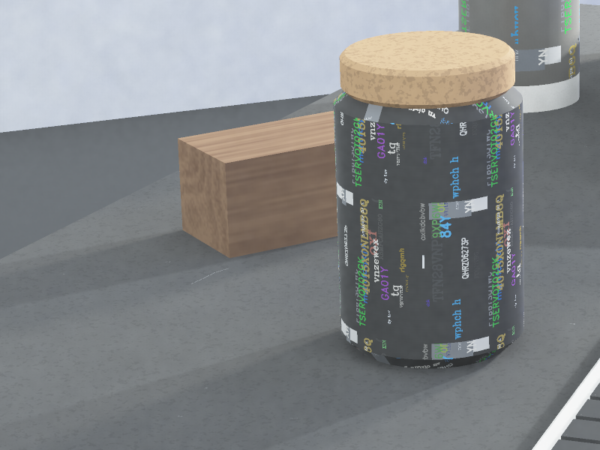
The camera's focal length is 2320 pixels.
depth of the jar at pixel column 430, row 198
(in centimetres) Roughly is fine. 89 centimetres
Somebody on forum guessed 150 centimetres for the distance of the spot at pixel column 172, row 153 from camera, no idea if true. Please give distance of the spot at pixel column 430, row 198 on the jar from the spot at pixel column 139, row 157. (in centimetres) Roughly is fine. 363 centimetres
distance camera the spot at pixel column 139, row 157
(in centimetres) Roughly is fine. 450 centimetres
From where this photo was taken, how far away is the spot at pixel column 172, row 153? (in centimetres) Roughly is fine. 452 centimetres
